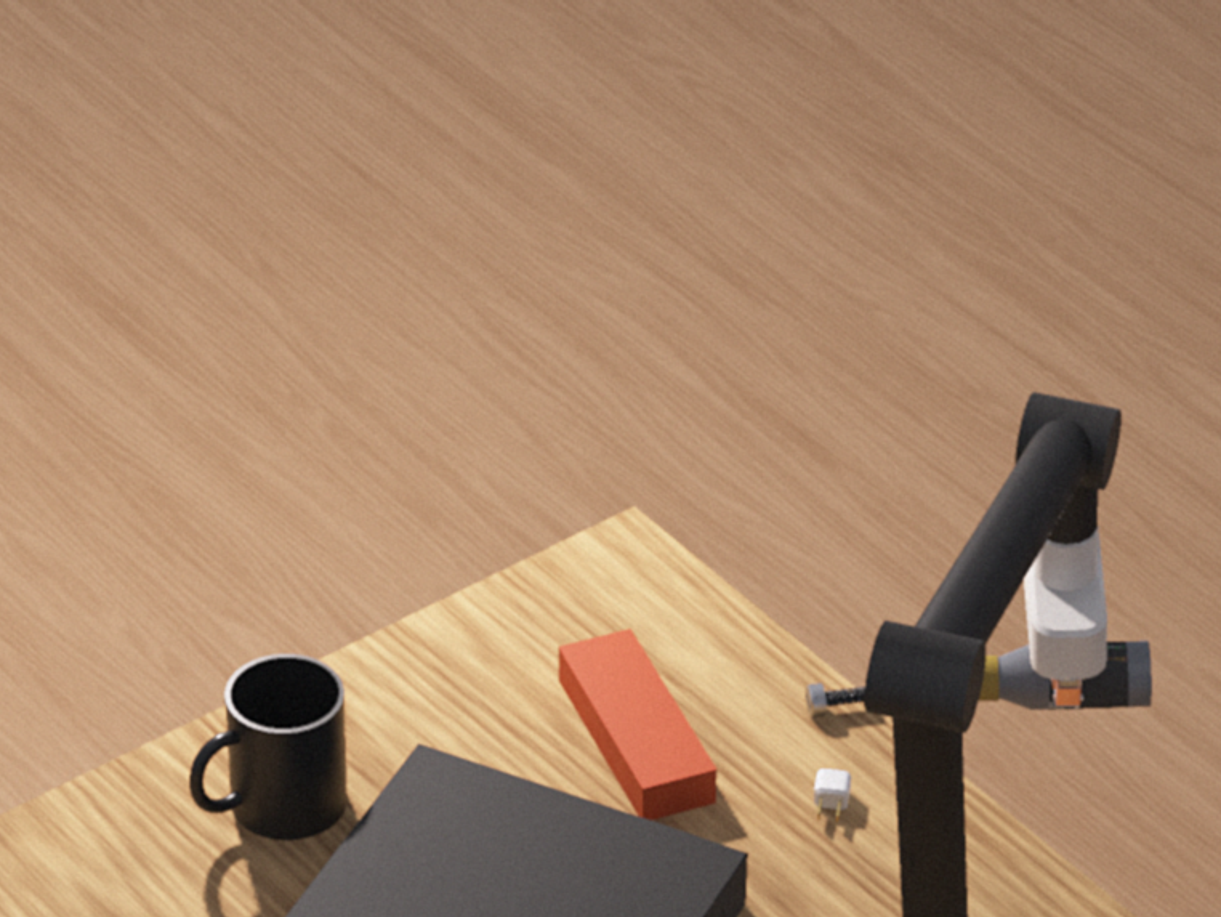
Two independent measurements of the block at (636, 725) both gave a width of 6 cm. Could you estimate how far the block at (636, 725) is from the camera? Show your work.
True span = 6.0 cm (as stated)
Opposite edges: (599, 747), (675, 702)
Span in pixels = √((675 - 599)² + (747 - 702)²) = 88 px
Focal length ≈ 5160 px
Depth = focal length · true span / span in pixels = 5160 · 6.0 / 88 = 351.8 cm
